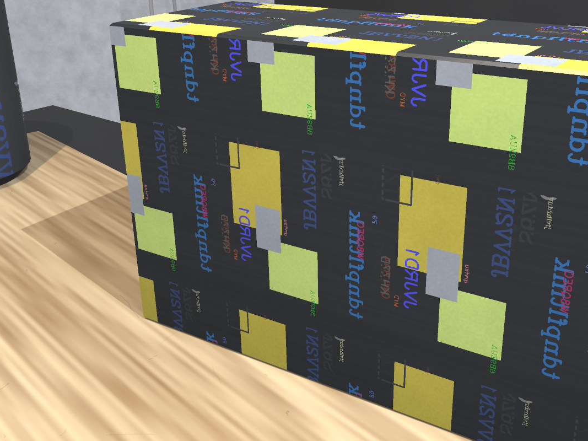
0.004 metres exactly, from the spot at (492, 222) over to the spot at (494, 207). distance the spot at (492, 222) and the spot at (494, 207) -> 0.004 metres
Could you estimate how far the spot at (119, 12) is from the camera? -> approximately 2.729 metres
